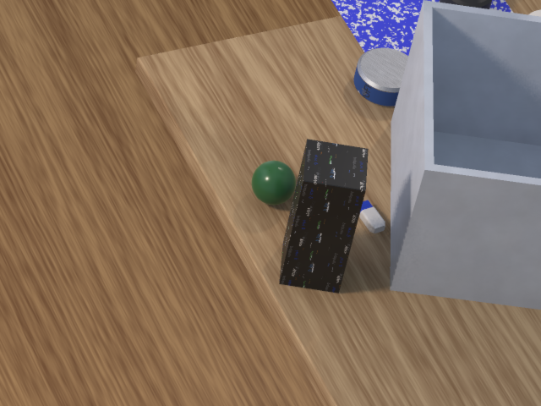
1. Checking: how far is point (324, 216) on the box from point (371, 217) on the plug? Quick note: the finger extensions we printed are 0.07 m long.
approx. 0.19 m
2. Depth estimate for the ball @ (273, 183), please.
approx. 3.07 m
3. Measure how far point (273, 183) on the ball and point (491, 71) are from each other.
approx. 0.33 m
